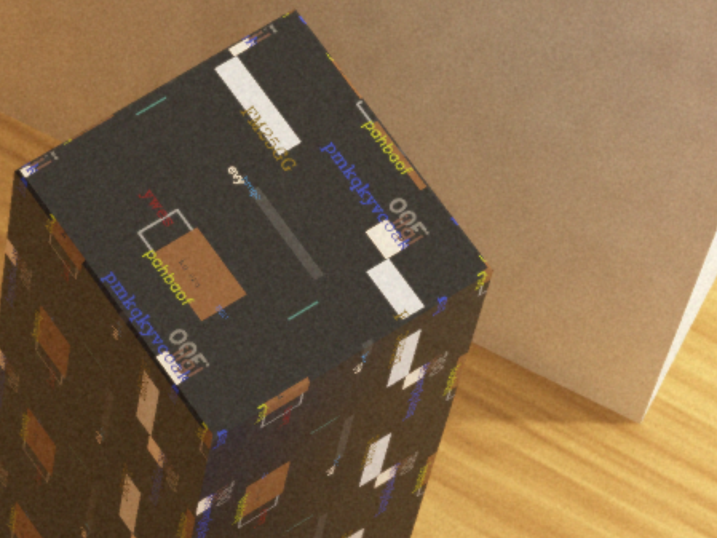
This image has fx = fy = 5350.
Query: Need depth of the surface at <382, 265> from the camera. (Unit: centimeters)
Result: 103
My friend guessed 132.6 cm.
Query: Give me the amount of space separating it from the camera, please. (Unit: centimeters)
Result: 103
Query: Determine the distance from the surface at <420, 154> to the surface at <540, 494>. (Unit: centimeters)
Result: 9.8
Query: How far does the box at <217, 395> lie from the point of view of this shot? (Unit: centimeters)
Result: 101.5
